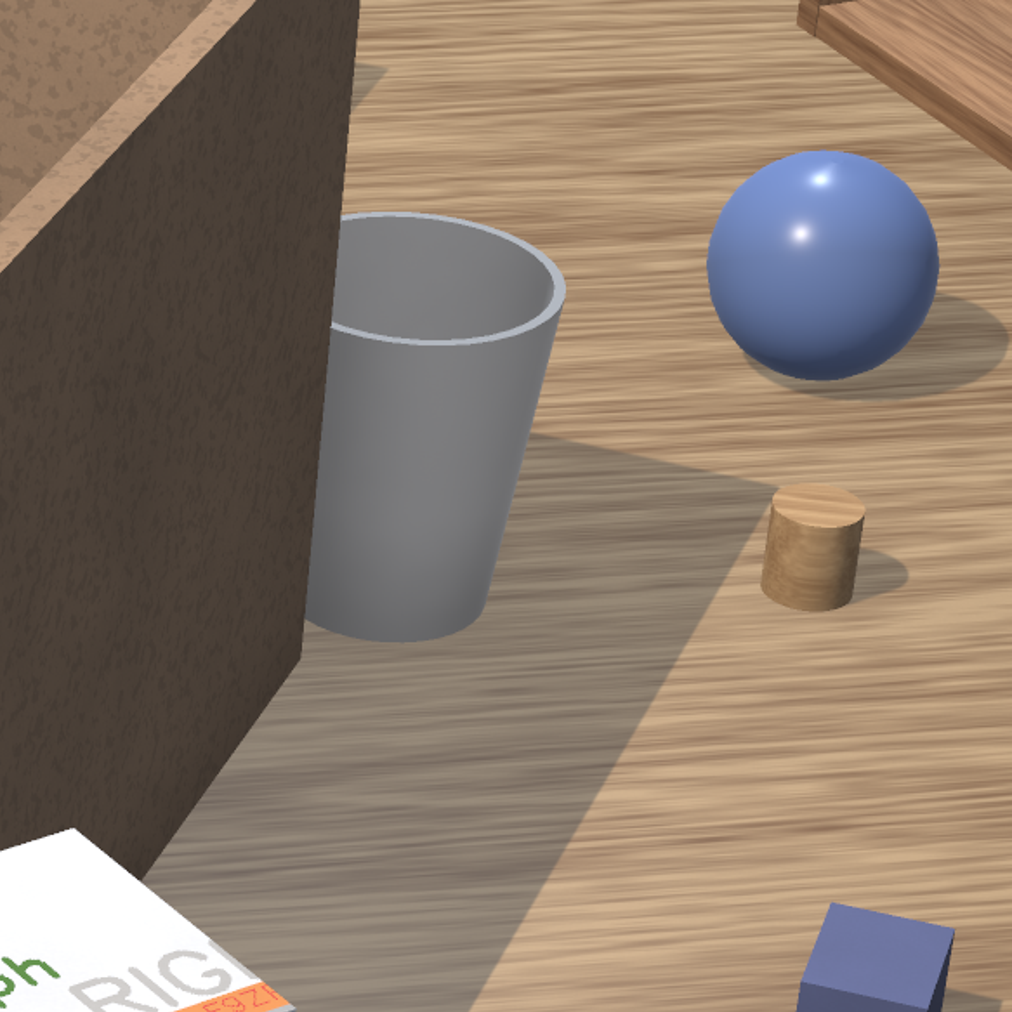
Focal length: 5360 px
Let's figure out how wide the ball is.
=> Edge to edge, the ball spans 0.07 m.
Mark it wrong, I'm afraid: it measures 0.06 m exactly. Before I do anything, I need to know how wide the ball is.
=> The width across the ball works out to 0.06 m.
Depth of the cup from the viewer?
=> The depth of the cup is 1.27 m.
